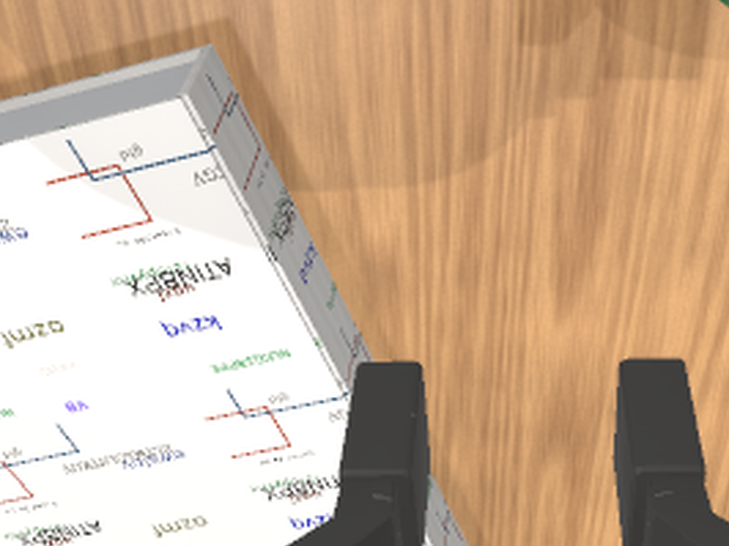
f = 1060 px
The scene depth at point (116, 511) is 26.7 centimeters.
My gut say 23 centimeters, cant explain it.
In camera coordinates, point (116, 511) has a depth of 26.7 centimeters.
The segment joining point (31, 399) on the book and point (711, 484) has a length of 16.5 centimeters.
